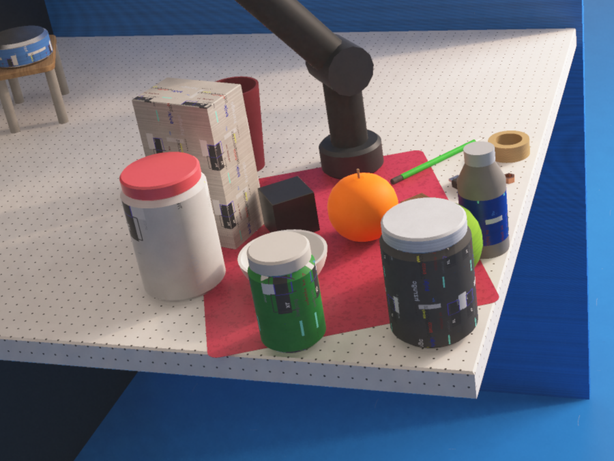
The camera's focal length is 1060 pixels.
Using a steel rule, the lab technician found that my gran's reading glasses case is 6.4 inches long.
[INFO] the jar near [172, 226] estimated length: 5.7 inches.
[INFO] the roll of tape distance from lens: 48.3 inches.
